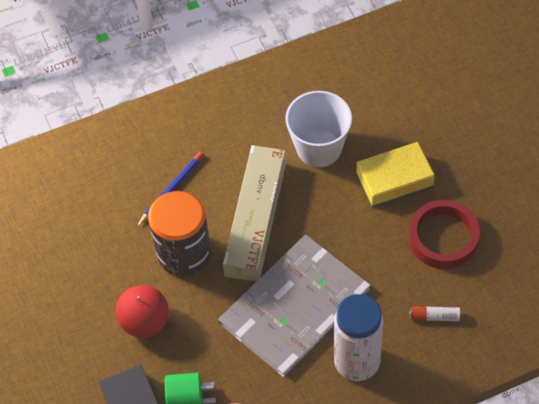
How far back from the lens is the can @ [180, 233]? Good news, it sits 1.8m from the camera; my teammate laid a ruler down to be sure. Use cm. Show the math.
Depth: about 180.0 cm, as given
There's nothing to calculate: the depth is 180.0 cm.
